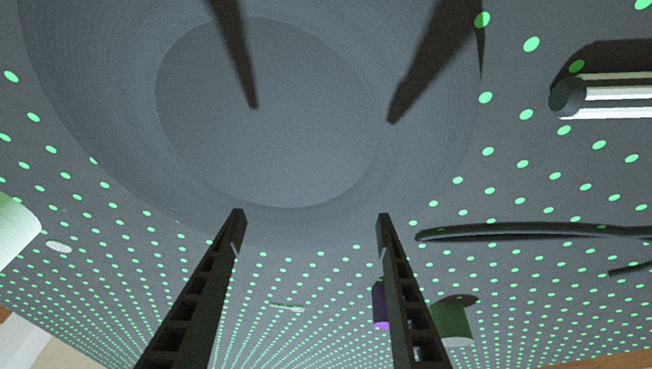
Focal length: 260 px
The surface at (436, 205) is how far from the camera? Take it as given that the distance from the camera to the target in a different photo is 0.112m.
Somewhere near 0.208m.
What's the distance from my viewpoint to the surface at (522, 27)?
I'd say 0.117m.
